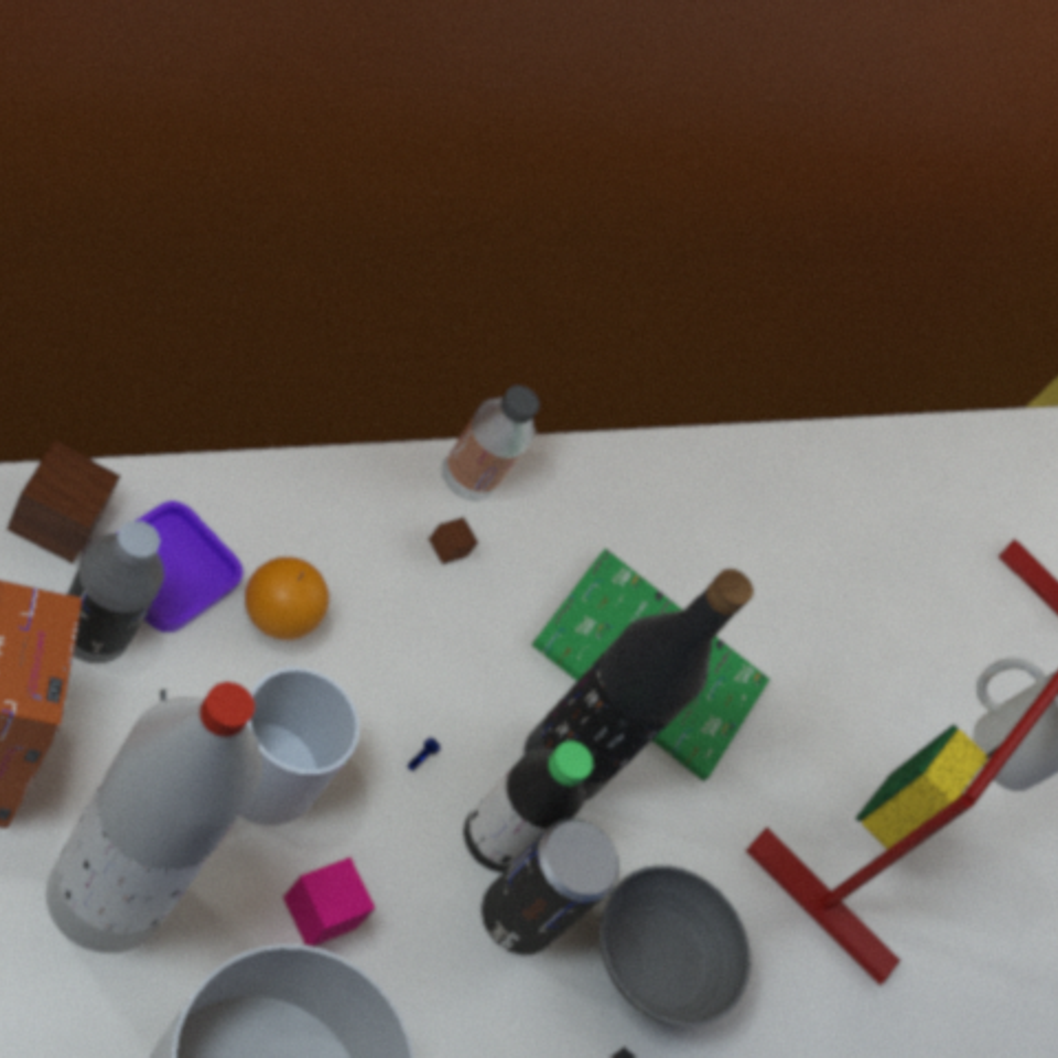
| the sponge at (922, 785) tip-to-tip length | 12 centimeters |
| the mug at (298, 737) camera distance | 158 centimeters |
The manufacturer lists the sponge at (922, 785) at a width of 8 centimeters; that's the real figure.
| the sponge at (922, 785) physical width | 8 centimeters |
